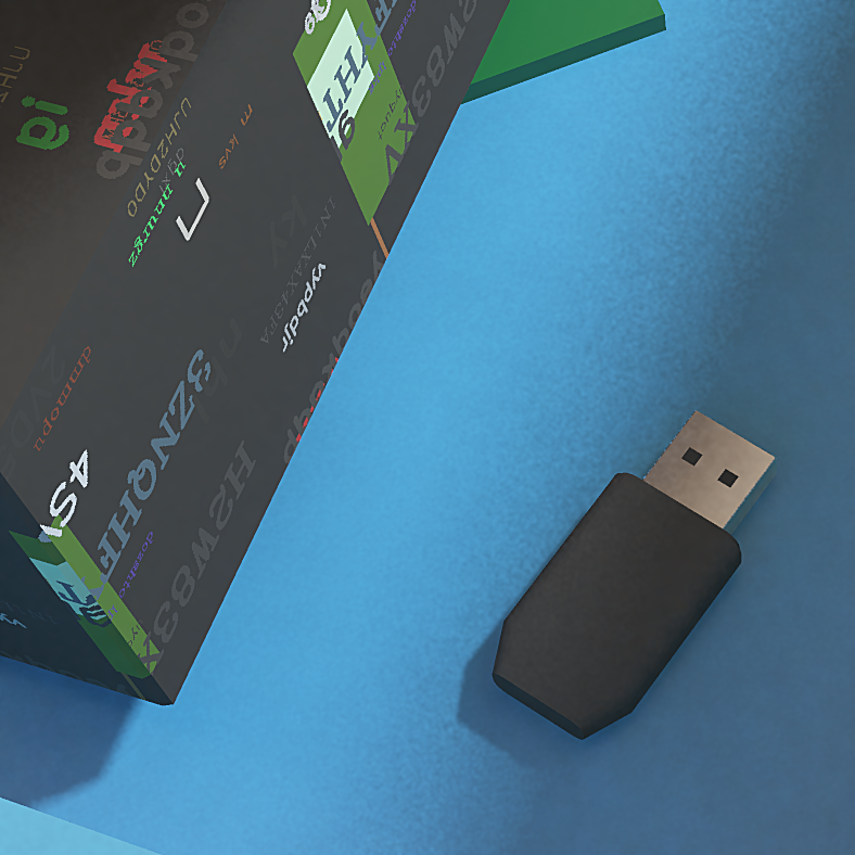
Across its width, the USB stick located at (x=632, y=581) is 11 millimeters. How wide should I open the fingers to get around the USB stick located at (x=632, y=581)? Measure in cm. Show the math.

Real span ≈ 1.1 cm (given)
So the width is 1.1 cm.
